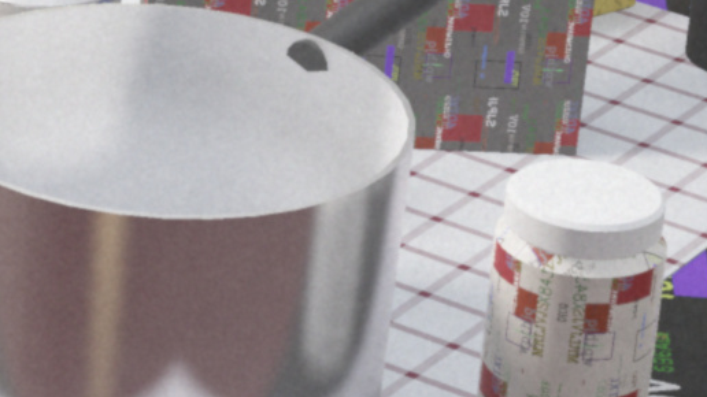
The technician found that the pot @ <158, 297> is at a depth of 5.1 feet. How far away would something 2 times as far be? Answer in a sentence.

That comes to 10.2 feet.

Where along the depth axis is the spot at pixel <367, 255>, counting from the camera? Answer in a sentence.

The camera depth at the spot at pixel <367, 255> is 5.2 feet.

